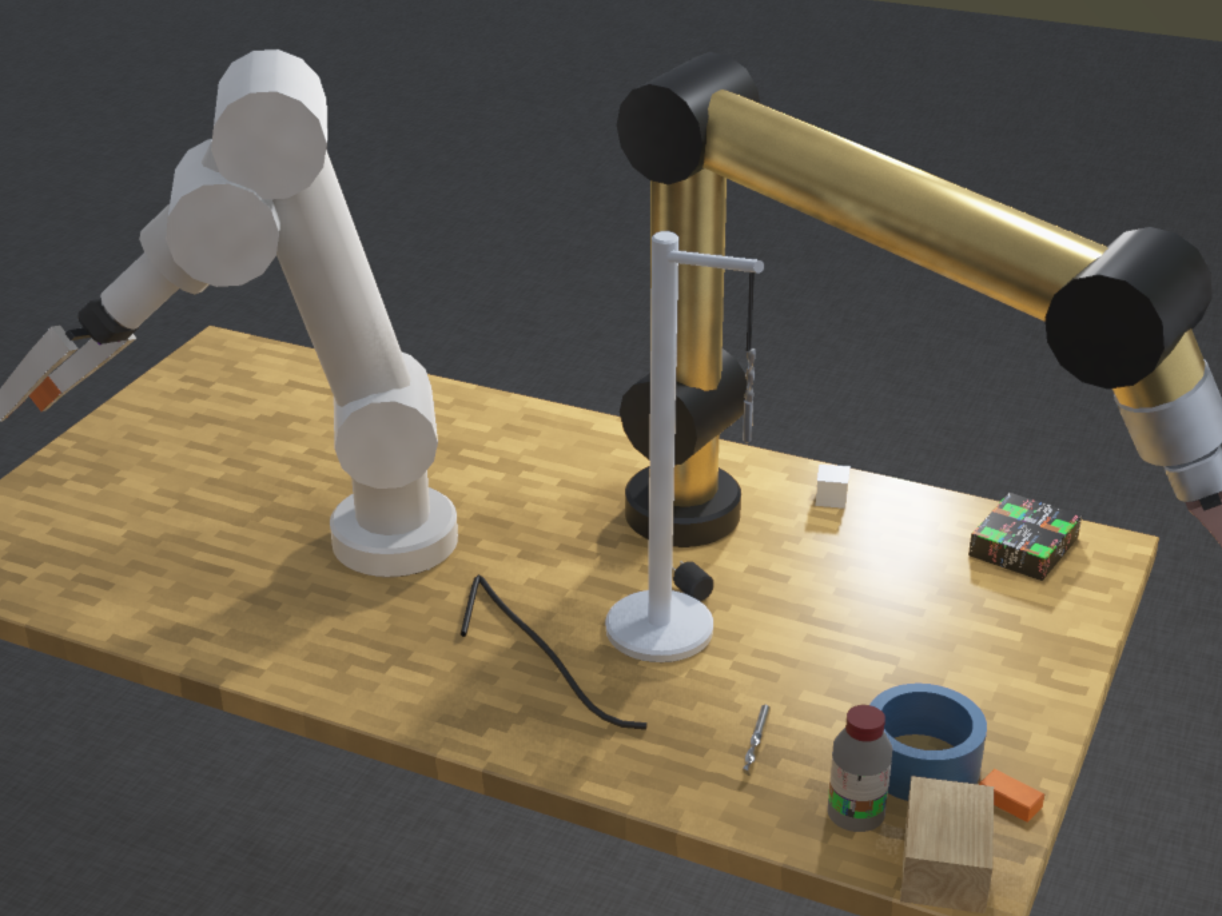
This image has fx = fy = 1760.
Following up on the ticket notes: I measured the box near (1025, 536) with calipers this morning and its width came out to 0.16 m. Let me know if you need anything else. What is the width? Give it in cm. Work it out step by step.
Real span ≈ 16.0 cm (given)
There's nothing to calculate: the width is 16.0 cm.
